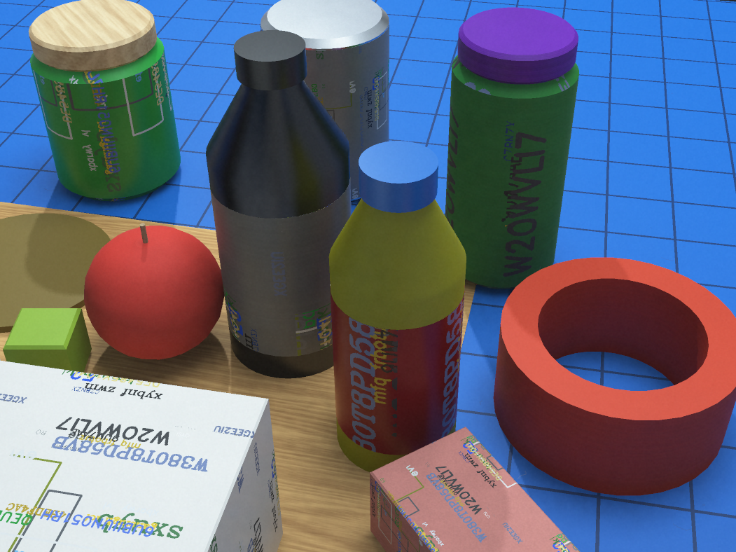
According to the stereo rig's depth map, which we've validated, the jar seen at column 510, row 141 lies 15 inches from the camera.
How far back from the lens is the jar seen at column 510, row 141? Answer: 15 inches
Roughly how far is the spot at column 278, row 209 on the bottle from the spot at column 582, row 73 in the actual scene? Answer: 12.4 inches
